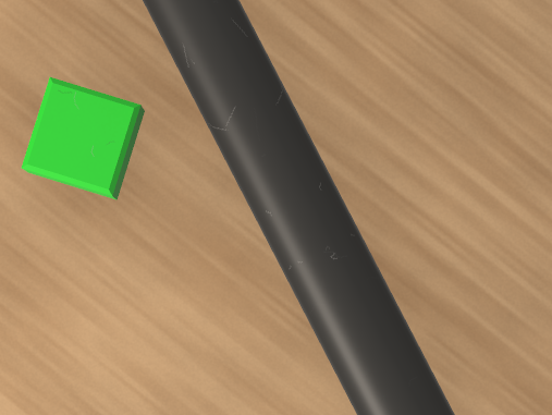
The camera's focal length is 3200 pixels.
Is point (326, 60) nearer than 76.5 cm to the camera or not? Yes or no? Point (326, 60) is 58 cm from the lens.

yes

